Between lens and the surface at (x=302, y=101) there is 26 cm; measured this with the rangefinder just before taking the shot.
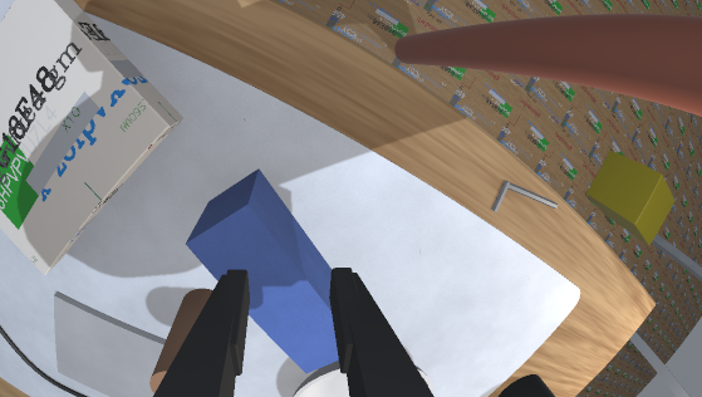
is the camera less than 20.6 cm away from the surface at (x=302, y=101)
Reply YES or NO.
NO
